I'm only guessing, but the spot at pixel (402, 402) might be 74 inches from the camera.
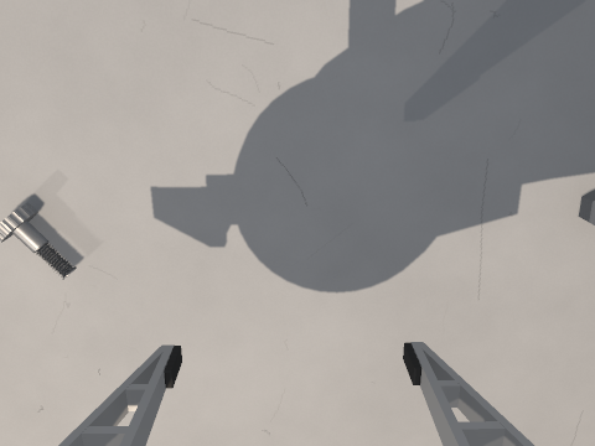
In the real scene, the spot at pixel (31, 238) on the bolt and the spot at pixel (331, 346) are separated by 6 inches, point to point.
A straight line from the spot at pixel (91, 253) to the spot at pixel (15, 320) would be 2 inches long.
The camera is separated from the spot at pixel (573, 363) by 10 inches.
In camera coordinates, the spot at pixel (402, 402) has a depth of 10 inches.
